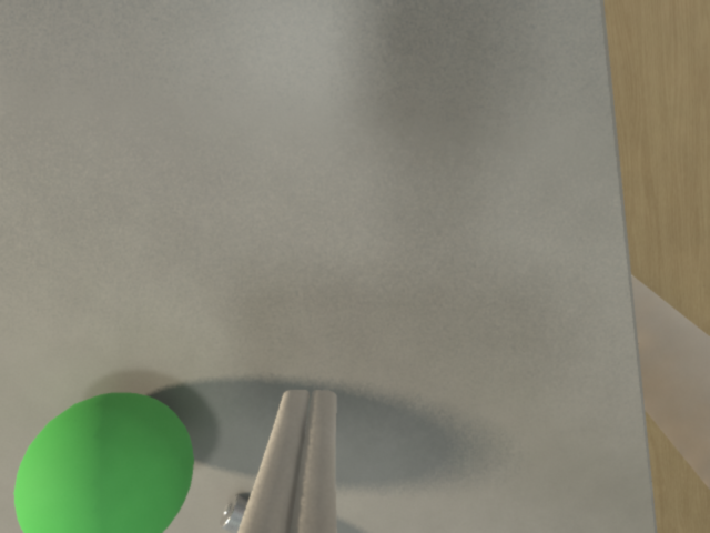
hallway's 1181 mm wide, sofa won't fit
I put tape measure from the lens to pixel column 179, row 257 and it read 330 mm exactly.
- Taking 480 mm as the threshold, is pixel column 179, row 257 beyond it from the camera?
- no
